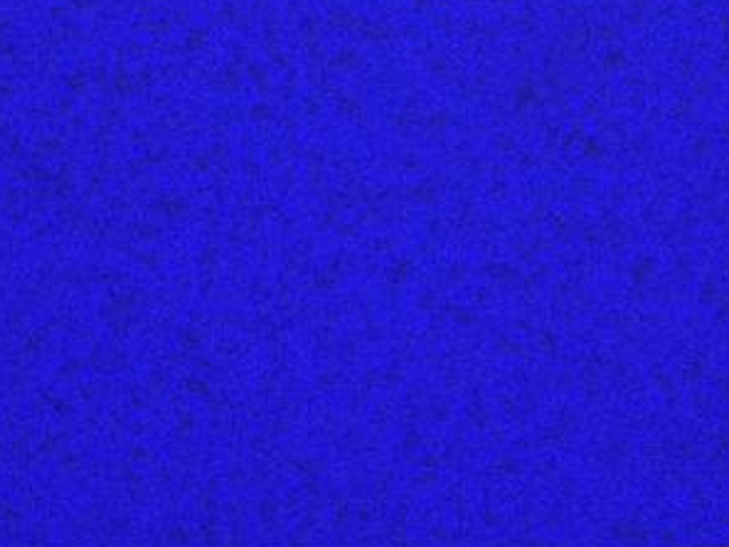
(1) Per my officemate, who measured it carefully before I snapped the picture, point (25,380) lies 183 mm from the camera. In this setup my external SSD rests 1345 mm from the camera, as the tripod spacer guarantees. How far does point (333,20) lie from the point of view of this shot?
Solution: around 172 mm
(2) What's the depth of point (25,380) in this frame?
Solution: 183 mm
